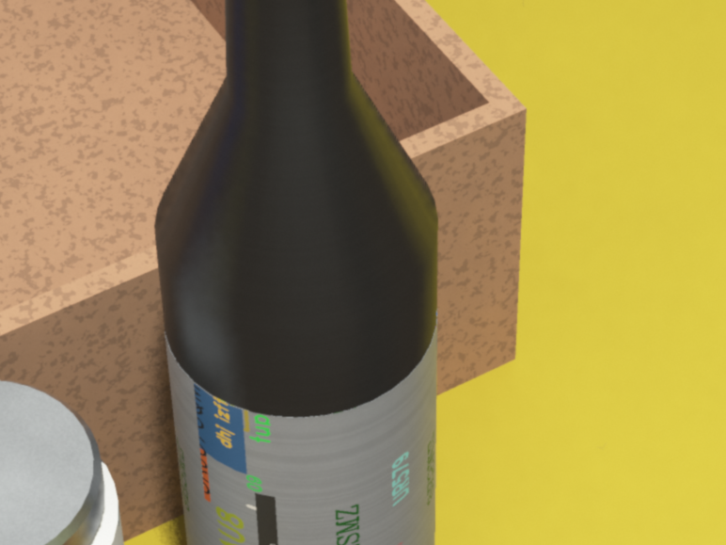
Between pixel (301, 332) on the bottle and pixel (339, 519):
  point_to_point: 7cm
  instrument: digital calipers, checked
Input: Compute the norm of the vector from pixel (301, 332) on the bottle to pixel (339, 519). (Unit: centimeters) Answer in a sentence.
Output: Measured point to point, pixel (301, 332) on the bottle and pixel (339, 519) are 7cm apart.
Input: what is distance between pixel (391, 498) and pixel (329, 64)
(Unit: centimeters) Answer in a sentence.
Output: Measured in 3D, the distance from pixel (391, 498) to pixel (329, 64) is 13.1cm.
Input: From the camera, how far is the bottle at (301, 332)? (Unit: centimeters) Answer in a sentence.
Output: In camera coordinates, the bottle at (301, 332) has a depth of 57.7cm.
